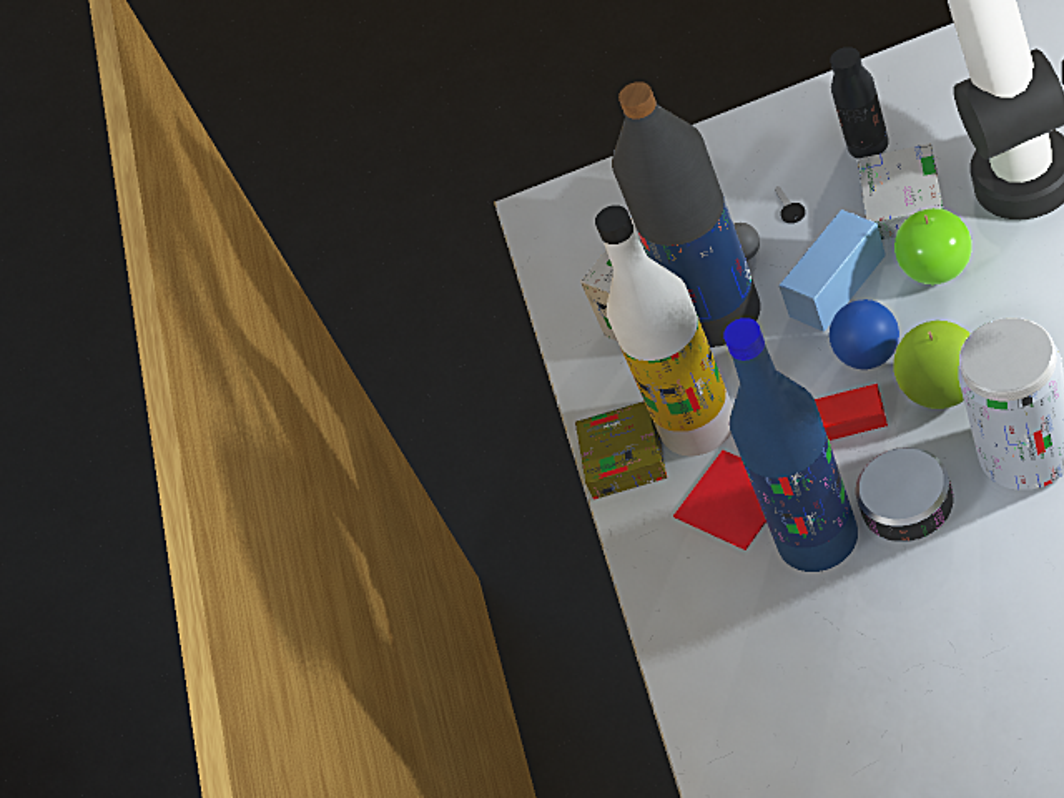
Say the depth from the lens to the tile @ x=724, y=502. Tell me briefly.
Maybe 199cm.
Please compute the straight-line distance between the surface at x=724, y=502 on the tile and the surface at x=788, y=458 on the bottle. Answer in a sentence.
That's roughly 21cm.
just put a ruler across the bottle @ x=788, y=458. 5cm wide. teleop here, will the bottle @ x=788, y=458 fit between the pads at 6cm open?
yes
